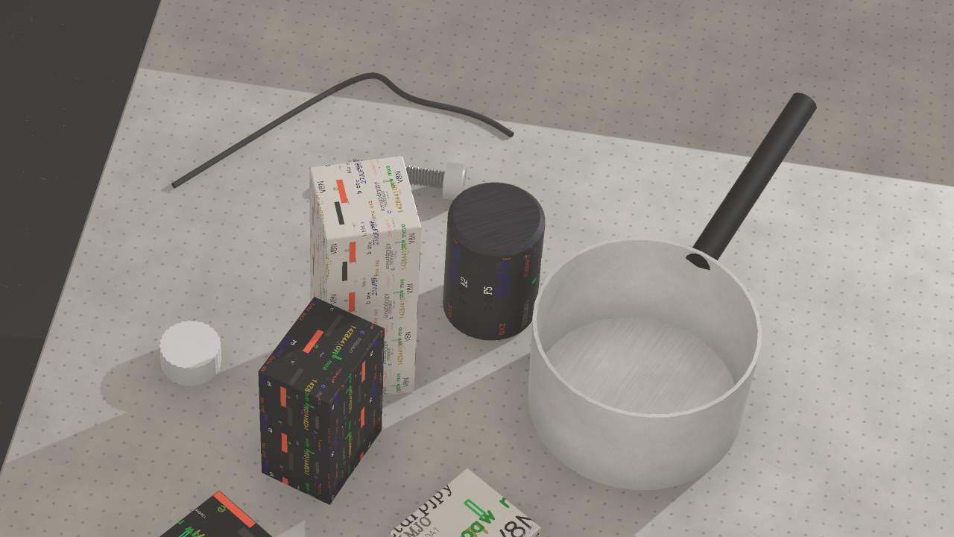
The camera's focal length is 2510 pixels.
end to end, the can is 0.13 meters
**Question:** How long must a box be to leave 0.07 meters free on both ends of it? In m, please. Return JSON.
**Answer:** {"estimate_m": 0.27}

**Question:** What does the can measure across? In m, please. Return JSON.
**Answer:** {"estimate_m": 0.08}

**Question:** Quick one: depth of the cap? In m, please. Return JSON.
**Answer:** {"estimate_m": 1.98}

